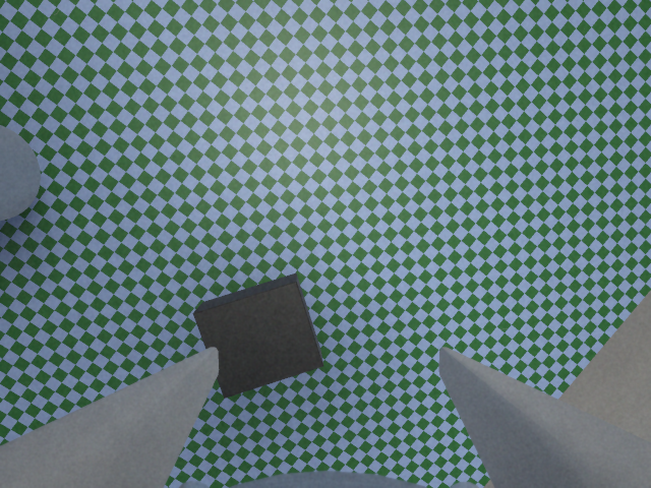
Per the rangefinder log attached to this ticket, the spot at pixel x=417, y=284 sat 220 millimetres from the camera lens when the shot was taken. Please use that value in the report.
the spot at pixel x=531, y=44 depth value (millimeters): 208
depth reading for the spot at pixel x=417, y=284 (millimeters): 220
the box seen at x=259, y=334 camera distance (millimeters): 193
